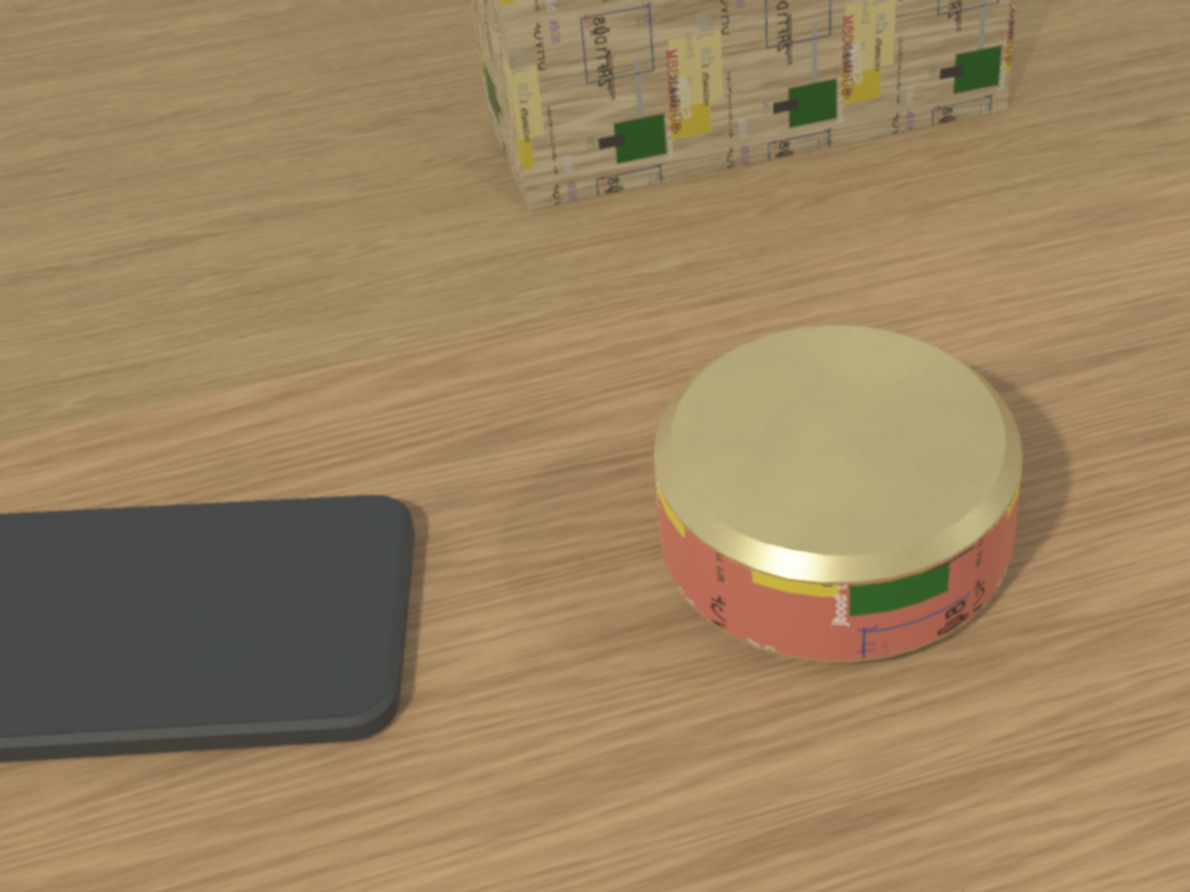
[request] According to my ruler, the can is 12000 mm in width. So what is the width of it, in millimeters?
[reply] It looks closer to 81 mm, so I'd double-check that 12000 mm.
